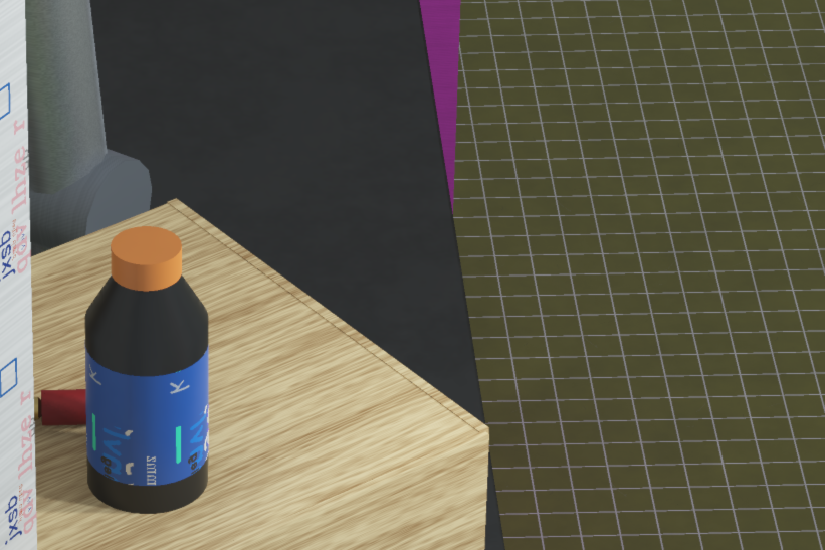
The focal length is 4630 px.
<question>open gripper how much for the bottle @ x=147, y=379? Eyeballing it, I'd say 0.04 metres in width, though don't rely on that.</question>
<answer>0.05 metres</answer>
